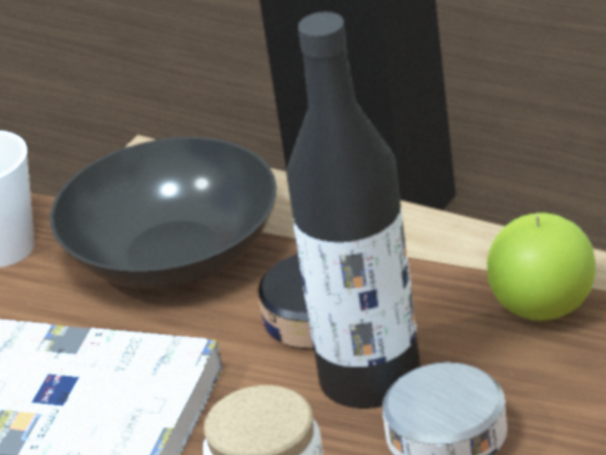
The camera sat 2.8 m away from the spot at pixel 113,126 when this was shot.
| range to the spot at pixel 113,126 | 2.8 m |
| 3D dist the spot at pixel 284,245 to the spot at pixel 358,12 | 1.02 m |
